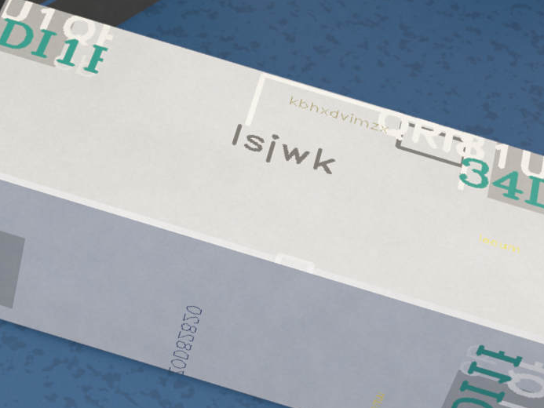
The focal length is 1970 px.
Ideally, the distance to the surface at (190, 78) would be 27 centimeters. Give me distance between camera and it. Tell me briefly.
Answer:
36.6 centimeters.
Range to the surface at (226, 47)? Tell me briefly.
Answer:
I'd say 43.1 centimeters.
